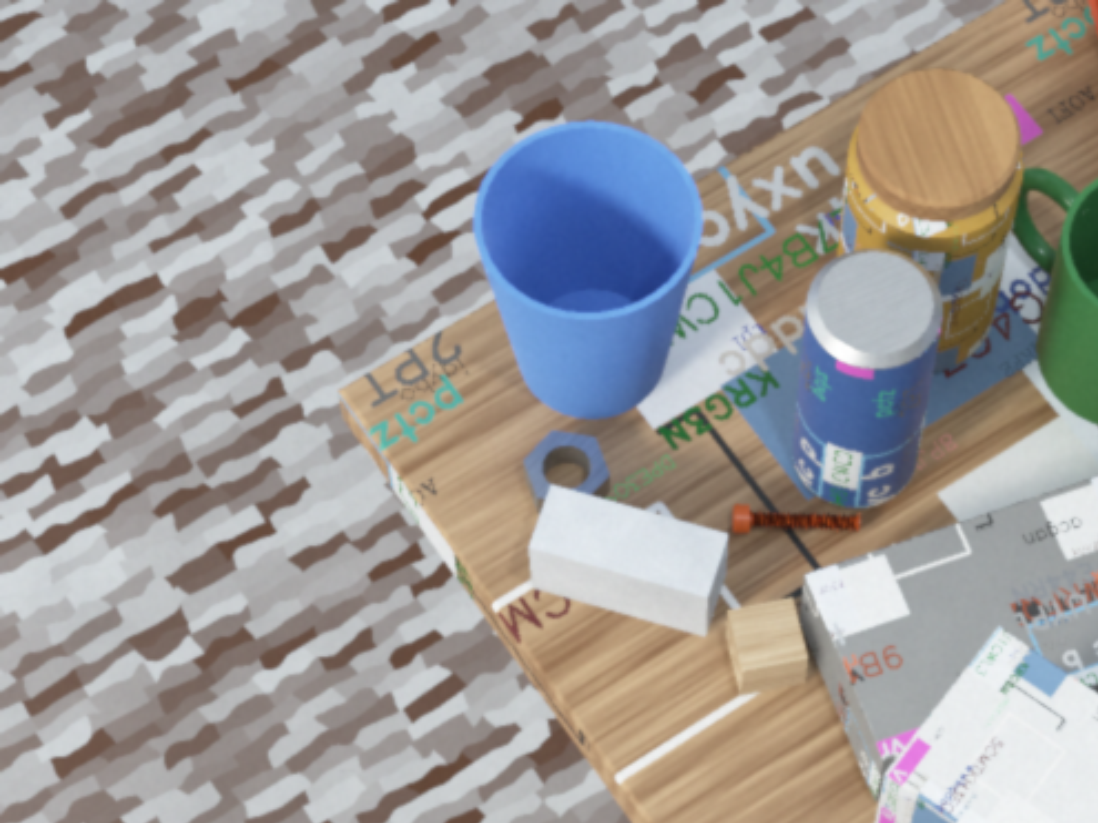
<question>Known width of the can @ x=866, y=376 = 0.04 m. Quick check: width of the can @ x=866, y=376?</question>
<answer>0.04 m</answer>
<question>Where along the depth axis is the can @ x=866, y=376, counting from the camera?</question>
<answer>0.96 m</answer>
